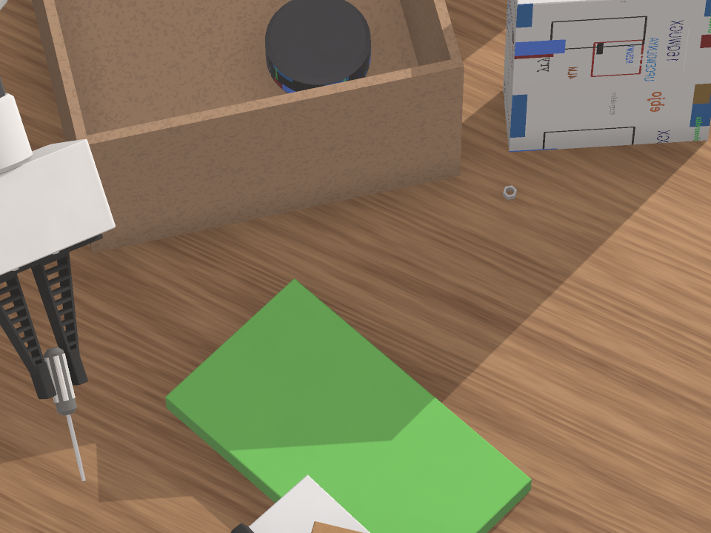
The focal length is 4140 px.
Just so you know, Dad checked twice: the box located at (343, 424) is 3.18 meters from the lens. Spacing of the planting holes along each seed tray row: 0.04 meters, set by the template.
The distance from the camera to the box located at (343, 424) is 3.18 meters.
